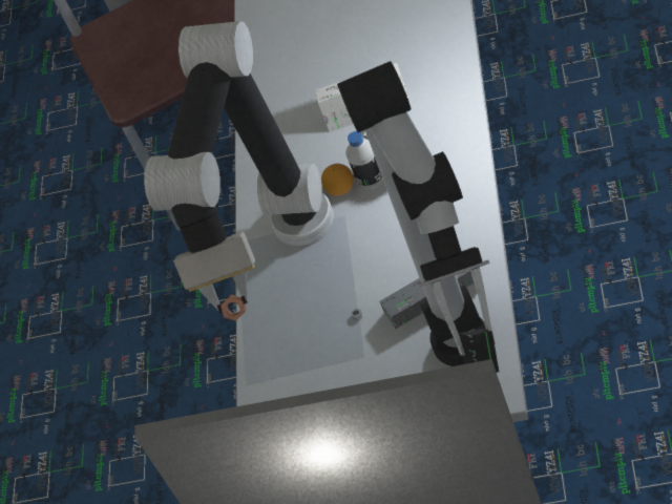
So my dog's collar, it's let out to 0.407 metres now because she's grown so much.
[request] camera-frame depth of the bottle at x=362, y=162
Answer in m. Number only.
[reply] 3.36
